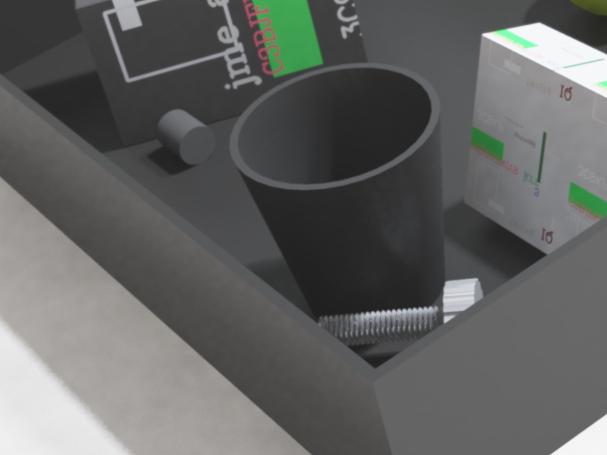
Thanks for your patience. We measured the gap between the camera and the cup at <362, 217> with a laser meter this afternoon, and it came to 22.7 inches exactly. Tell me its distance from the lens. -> 22.7 inches.
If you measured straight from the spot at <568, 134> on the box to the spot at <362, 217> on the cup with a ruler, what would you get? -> 3.2 inches.
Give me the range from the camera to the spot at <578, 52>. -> 24.1 inches.
